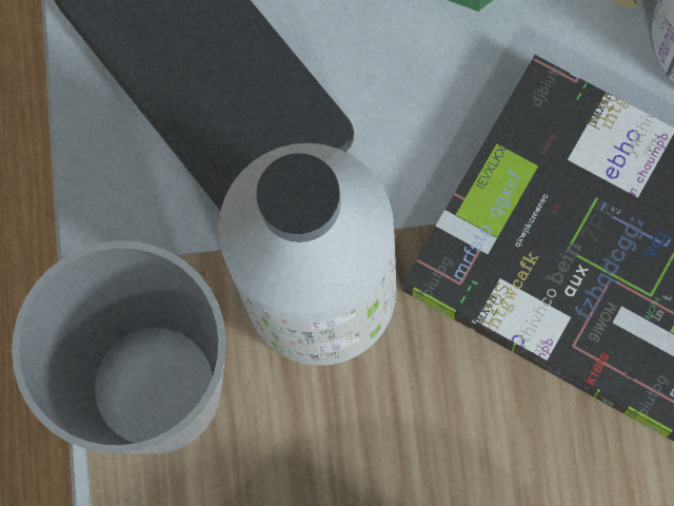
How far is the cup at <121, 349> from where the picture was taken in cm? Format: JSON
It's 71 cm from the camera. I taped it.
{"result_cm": 71}
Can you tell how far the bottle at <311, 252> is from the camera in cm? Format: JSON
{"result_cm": 59.2}
